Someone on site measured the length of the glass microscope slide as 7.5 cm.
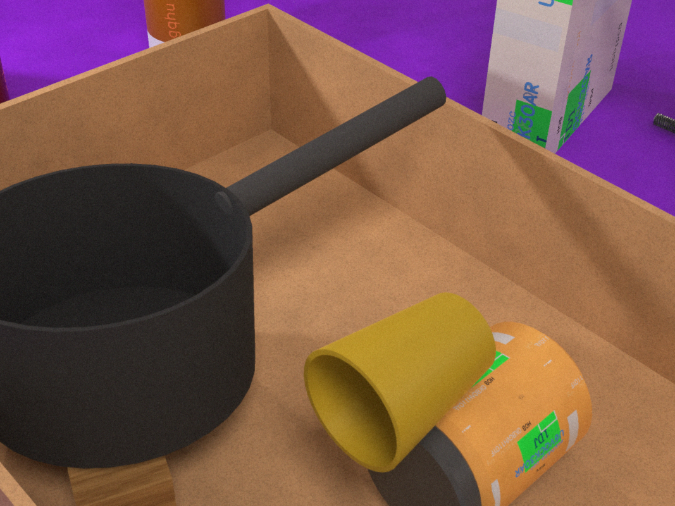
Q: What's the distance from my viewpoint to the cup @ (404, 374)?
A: 45.4 cm
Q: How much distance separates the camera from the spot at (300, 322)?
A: 67.9 cm
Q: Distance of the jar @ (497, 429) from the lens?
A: 50.7 cm
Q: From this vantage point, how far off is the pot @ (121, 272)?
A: 64.3 cm
